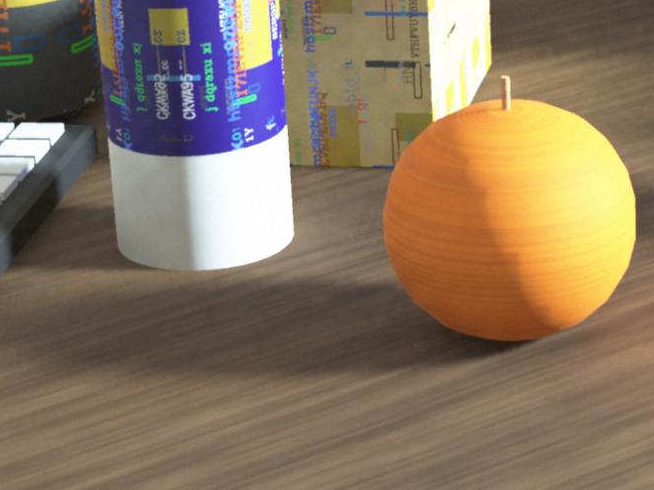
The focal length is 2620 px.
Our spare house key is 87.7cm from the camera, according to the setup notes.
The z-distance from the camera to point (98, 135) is 100.8cm.
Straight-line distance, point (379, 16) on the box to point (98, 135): 13.5cm.
